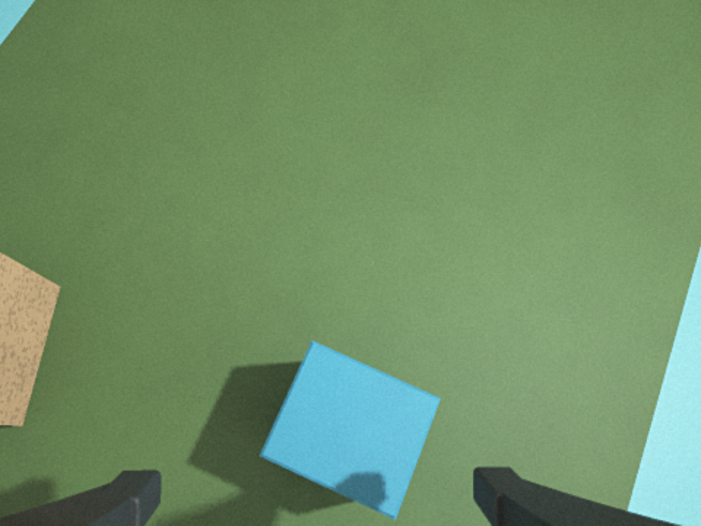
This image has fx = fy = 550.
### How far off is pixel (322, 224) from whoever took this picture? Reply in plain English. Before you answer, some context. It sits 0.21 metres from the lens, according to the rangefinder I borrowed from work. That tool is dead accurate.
The camera is 0.21 metres from pixel (322, 224).

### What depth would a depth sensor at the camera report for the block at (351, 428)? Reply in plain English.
0.144 metres from the camera.

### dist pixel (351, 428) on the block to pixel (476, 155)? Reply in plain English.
0.128 metres

